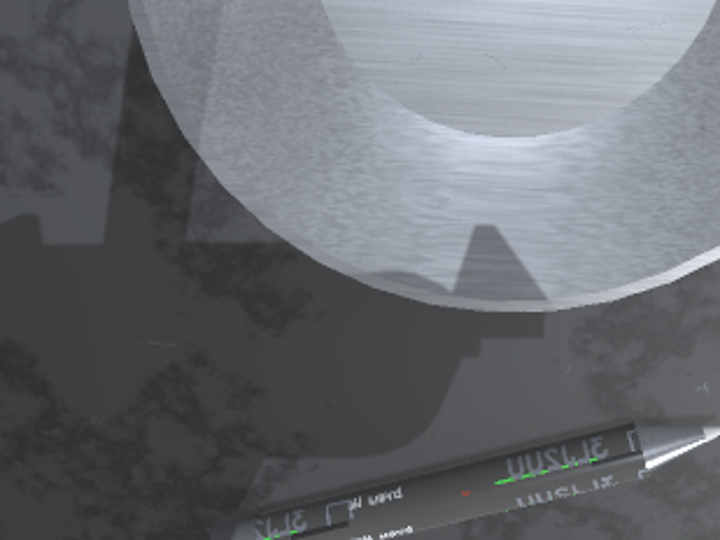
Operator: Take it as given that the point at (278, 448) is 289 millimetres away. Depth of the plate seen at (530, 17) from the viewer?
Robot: 221 millimetres.
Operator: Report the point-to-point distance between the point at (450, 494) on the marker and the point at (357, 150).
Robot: 102 millimetres.
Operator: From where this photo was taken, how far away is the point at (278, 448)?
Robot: 289 millimetres.
